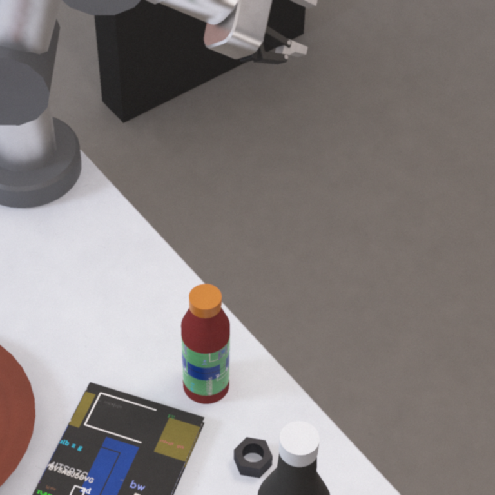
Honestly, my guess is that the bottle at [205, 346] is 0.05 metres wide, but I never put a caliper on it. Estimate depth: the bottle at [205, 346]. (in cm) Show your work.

True size ~ 4.5 cm
Endpoints: (181, 343), (229, 343)
Size in the image = 229 - 181 = 48 px
Focal length ~ 1310 px
Distance from the camera = focal length * true size / size in the image = 1310 * 4.5 / 48 = 122.8 cm
